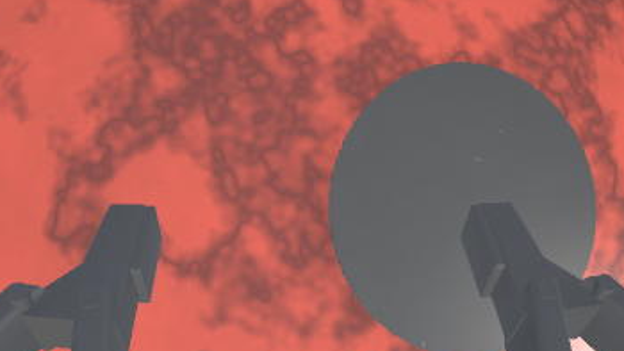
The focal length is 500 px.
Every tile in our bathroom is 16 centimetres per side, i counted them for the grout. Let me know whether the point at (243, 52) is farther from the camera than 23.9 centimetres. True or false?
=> false
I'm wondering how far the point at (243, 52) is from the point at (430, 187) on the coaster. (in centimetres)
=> roughly 7.4 centimetres
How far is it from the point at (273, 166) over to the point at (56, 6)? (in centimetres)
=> roughly 9.7 centimetres
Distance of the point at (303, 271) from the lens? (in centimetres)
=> roughly 15.2 centimetres
